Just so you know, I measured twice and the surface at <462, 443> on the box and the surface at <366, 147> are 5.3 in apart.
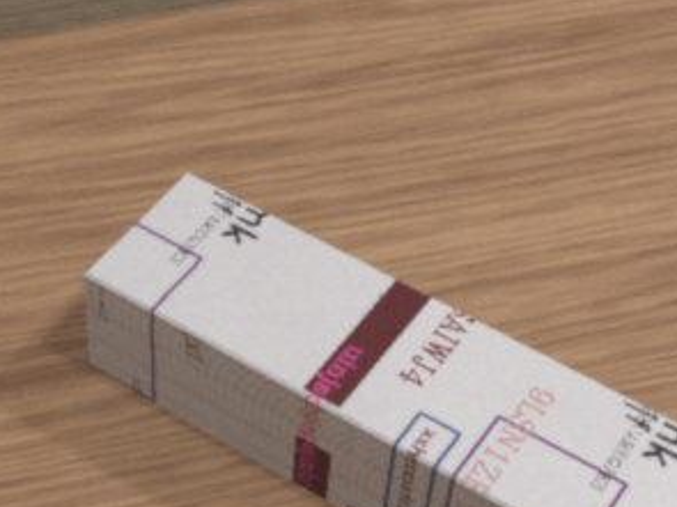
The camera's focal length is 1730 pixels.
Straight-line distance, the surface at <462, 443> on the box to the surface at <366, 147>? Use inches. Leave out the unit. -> 5.3
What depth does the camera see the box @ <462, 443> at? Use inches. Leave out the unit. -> 15
